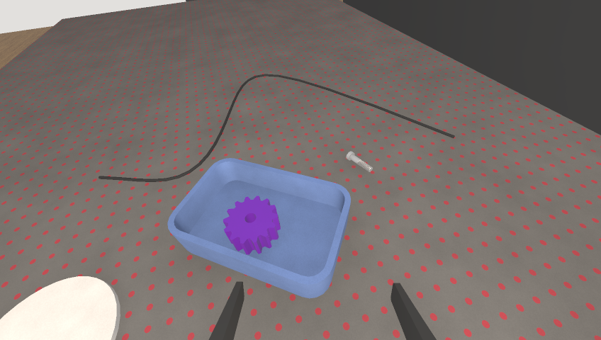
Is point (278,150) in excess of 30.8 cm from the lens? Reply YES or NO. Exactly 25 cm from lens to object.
NO
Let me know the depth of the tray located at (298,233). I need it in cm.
18.1 cm from the camera.
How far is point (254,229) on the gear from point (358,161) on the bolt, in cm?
11.5 cm
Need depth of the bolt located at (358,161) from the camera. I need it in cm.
The depth is 22.4 cm.
